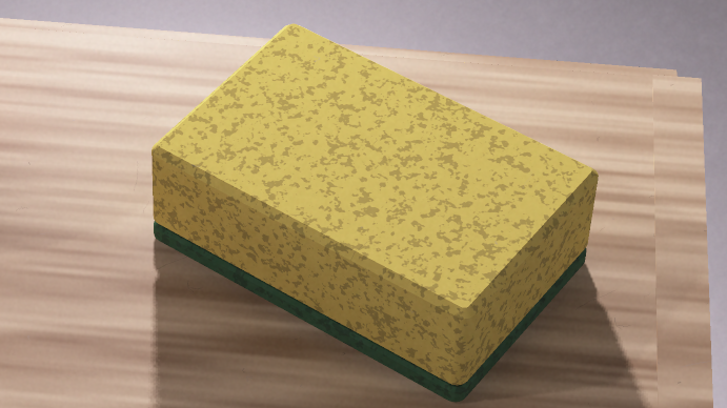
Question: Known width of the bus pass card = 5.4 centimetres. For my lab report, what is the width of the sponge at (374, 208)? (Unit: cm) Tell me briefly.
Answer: For the sponge at (374, 208), the width is 7.5 centimetres.

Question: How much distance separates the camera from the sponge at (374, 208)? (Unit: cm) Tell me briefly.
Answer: The sponge at (374, 208) has a depth from the camera of 64.5 centimetres.

